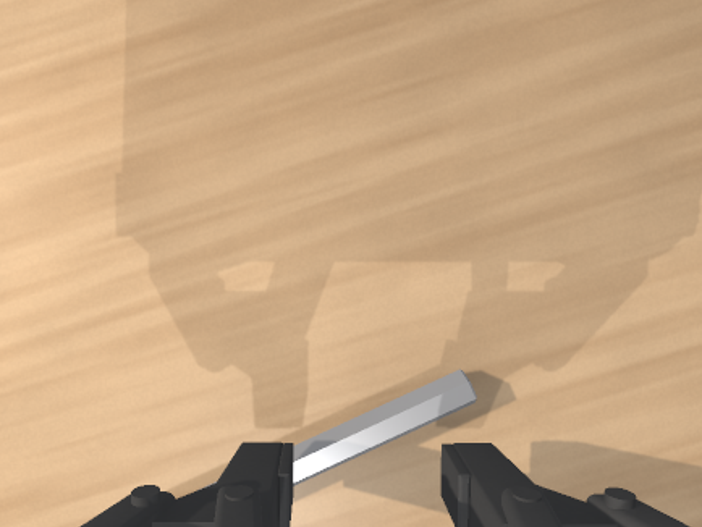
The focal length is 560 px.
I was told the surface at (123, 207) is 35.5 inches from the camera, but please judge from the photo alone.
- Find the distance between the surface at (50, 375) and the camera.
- Roughly 5.2 inches.
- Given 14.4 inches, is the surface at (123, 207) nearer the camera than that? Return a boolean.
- true
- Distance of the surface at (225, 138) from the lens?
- Its depth is about 5.2 inches.
